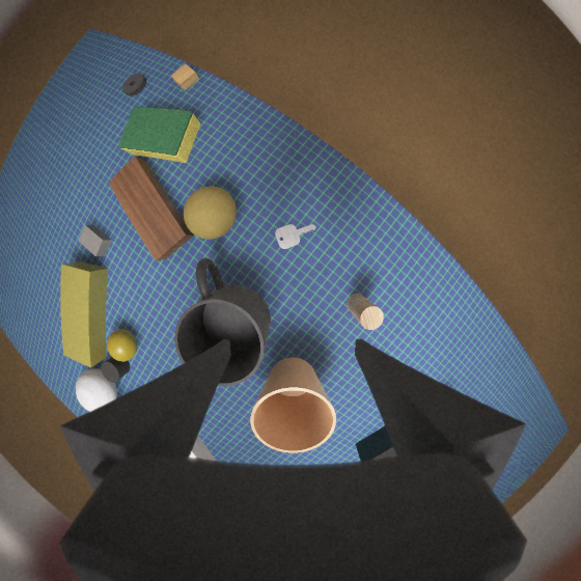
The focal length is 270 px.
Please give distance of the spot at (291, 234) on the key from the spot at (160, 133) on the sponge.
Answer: 19.4cm
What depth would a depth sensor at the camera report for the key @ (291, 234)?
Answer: 29.8cm
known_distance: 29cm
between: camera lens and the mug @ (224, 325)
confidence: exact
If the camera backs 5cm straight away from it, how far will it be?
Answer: 34cm
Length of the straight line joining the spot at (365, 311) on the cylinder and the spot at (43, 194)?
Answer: 46.4cm
